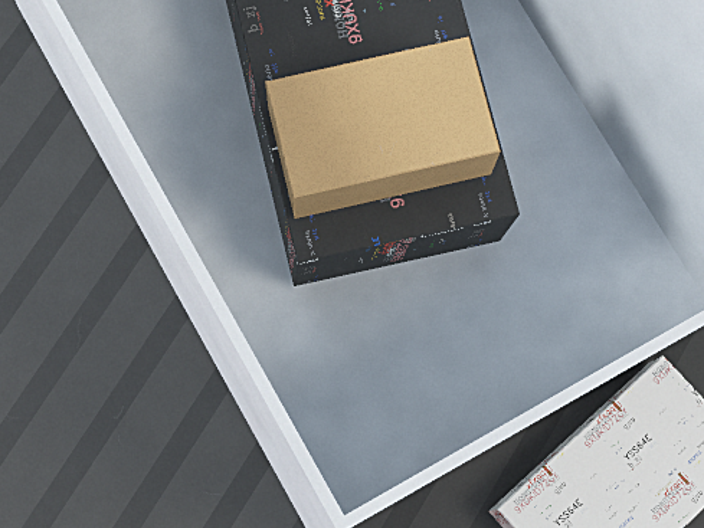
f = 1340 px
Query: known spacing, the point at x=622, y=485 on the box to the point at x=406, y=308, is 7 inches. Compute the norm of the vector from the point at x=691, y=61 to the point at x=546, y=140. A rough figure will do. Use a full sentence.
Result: The point at x=691, y=61 and the point at x=546, y=140 are 7 inches apart.
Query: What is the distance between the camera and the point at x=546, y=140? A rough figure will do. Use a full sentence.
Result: The point at x=546, y=140 has a depth from the camera of 36 inches.
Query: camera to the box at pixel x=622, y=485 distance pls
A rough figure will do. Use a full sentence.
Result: Measured from the camera, the box at pixel x=622, y=485 is 33 inches away.
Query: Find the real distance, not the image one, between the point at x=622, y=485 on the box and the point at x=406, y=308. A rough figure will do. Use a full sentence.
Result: Going straight from the point at x=622, y=485 on the box to the point at x=406, y=308 covers 7 inches.
